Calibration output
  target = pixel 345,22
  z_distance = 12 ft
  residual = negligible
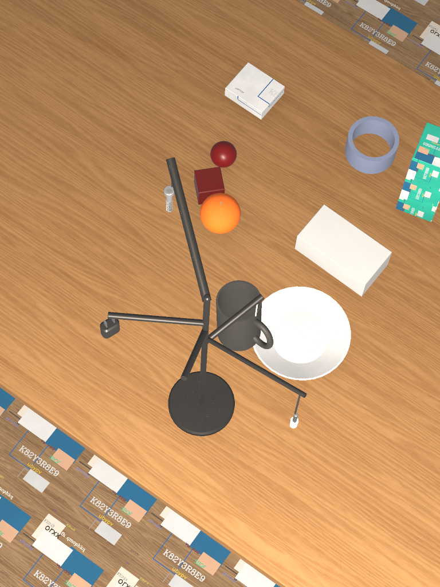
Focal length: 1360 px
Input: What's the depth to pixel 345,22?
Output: 12 ft
